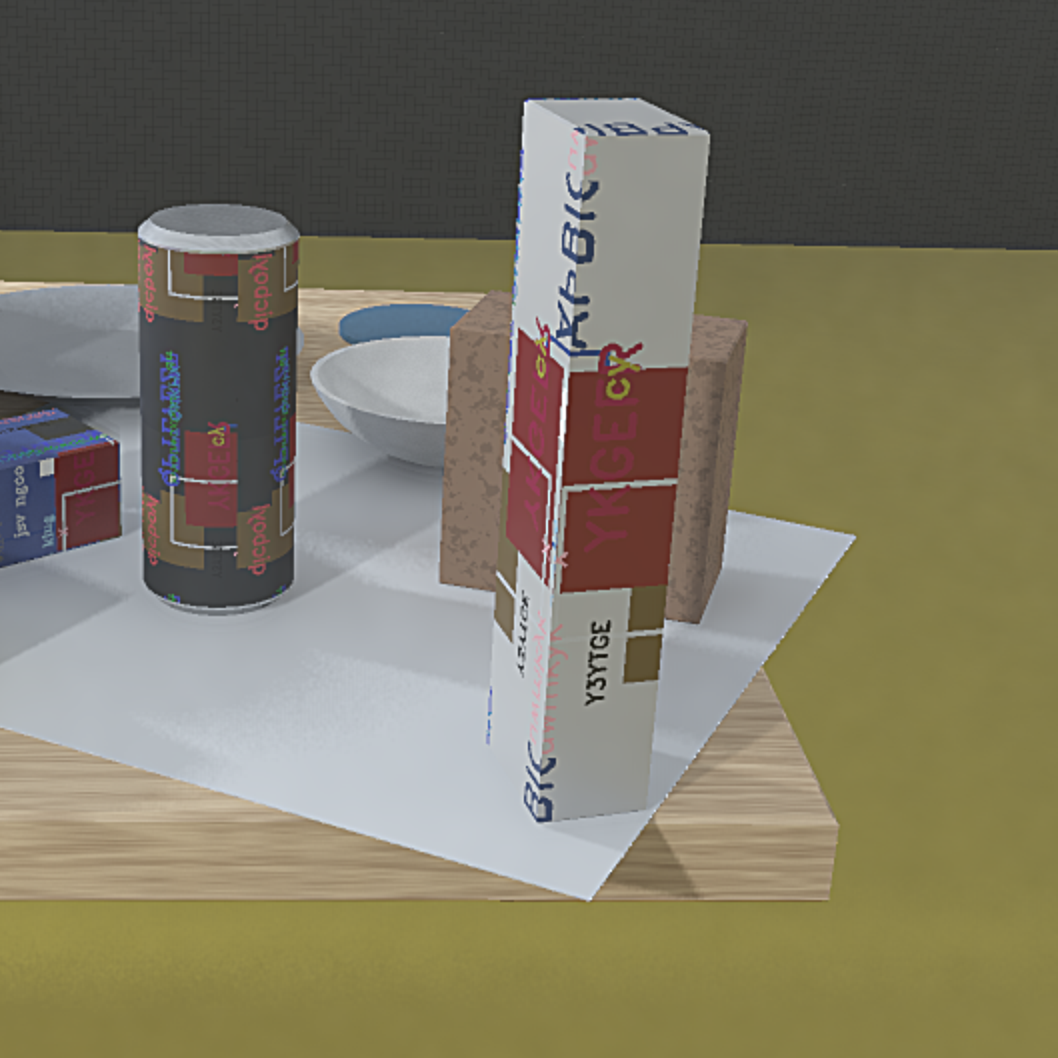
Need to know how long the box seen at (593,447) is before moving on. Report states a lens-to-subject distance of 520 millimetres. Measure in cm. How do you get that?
Distance from the camera ≈ 52.0 cm (your figure)
Endpoints: (575, 817), (618, 98)
Size in pixels = √((618 − 575)² + (817 − 98)²) = 720 px
Focal length ≈ 1900 px
True size = distance from the camera × size in pixels / focal length = 52.0 × 720 / 1900 = 19.7 cm
